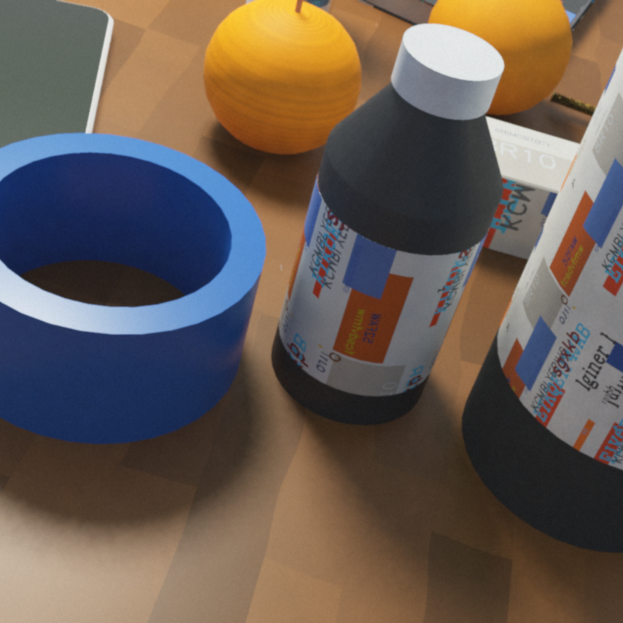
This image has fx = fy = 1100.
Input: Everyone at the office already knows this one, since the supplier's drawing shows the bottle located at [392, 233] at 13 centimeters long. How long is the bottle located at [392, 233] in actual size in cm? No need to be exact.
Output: 13
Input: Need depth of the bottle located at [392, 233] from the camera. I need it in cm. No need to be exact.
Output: 31
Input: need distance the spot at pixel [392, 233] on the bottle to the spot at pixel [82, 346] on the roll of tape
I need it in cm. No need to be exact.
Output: 9
